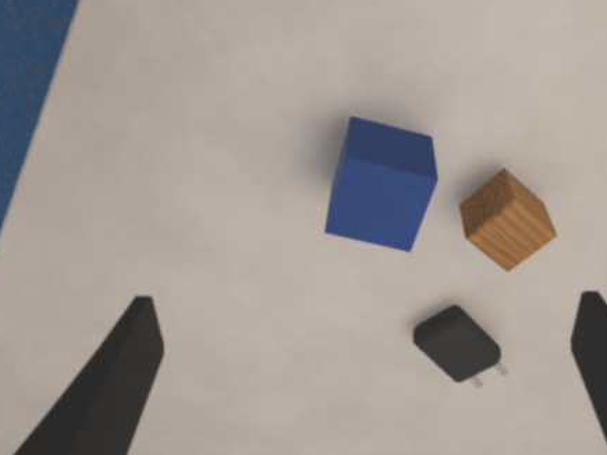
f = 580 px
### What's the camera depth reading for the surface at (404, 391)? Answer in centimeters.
40

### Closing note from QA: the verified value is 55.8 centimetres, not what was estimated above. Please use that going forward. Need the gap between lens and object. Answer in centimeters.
55.8

